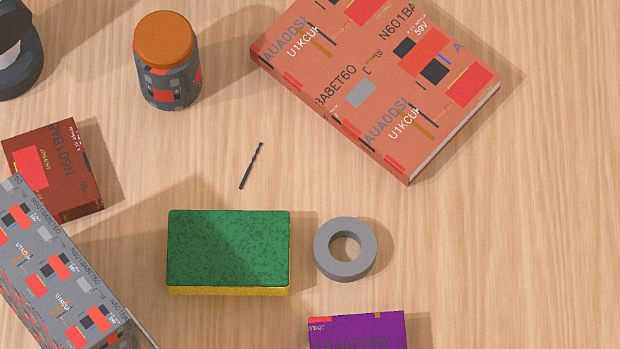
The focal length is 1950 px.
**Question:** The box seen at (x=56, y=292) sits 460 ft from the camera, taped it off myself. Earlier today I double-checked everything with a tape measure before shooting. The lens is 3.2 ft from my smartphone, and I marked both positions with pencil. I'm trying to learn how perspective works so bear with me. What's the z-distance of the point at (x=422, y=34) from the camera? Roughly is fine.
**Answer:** Estimated at 6 ft.

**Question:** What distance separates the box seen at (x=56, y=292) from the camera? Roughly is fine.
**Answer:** I think there's been a mix-up: it looks like 5 ft, not 460 ft.

